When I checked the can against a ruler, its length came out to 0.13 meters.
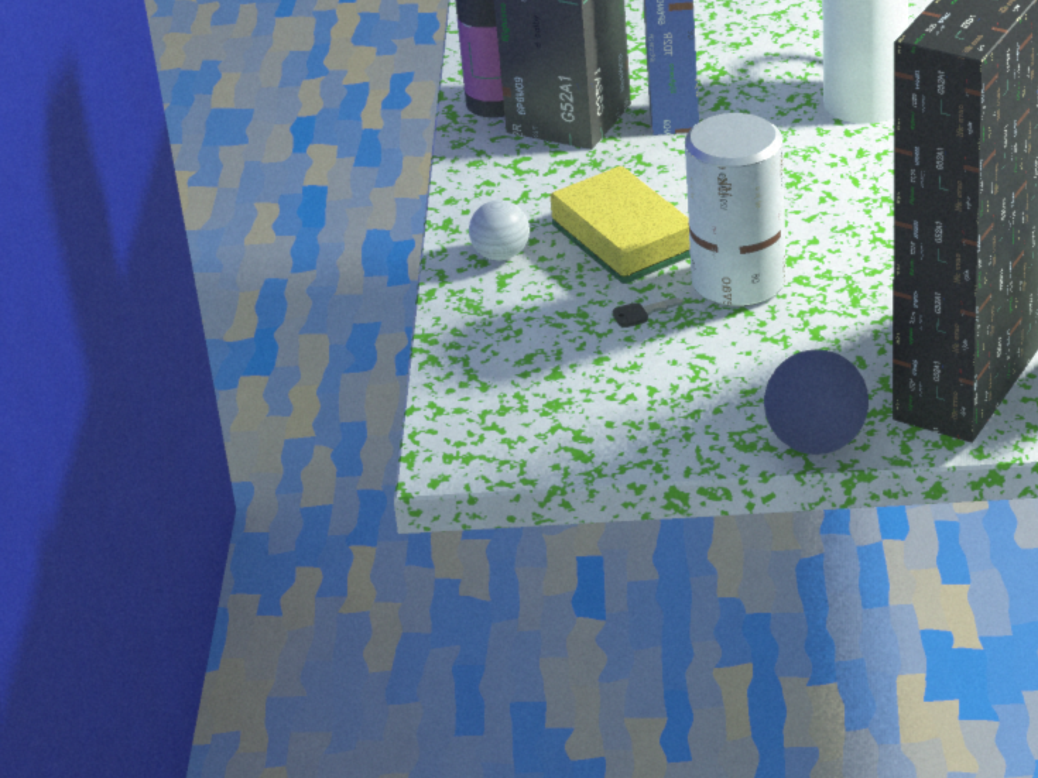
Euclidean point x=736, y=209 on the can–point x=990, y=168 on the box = 0.23 meters.
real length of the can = 0.13 meters.
